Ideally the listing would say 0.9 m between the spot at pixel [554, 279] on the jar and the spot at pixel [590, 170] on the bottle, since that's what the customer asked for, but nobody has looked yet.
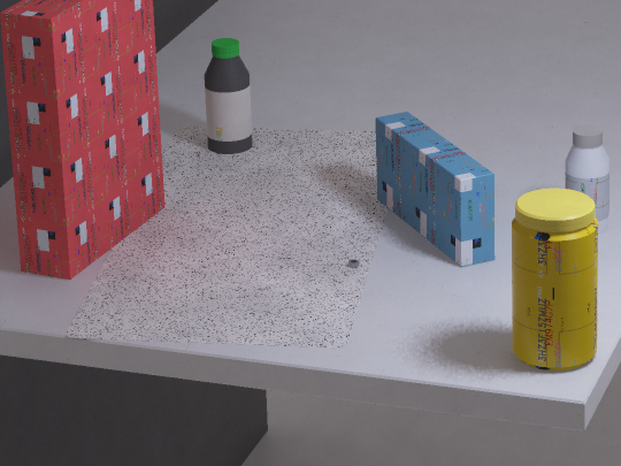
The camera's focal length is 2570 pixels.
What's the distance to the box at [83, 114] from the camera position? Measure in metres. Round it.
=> 2.5 m
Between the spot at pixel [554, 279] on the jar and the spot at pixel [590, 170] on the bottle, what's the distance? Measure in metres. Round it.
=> 0.3 m
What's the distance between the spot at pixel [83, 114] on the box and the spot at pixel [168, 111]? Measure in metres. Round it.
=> 0.4 m
